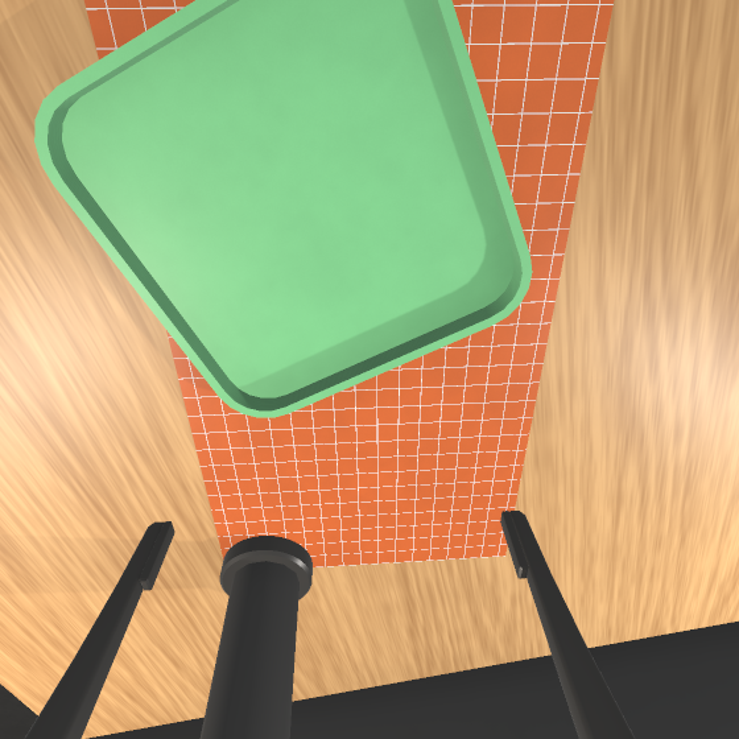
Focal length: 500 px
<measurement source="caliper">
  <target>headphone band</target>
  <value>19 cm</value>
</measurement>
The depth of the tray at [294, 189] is 31.6 cm.
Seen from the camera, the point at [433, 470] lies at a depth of 45.1 cm.
